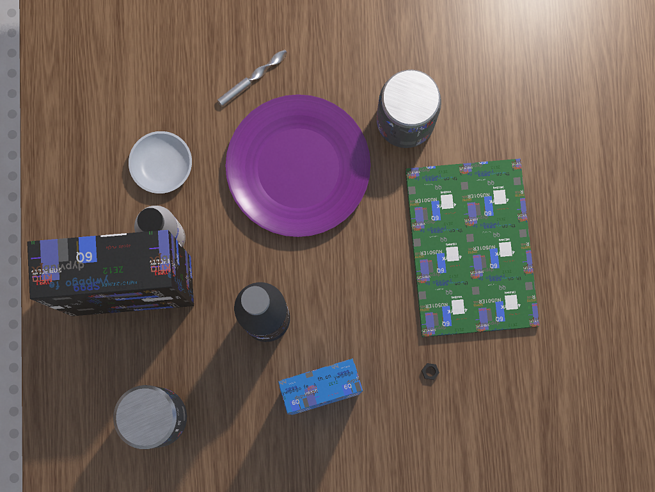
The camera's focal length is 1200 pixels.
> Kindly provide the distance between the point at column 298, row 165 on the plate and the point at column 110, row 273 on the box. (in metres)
I get 0.34 m.
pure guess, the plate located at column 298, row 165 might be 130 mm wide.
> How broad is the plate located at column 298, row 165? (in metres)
roughly 0.18 m
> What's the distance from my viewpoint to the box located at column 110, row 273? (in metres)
Approximately 1.32 m.
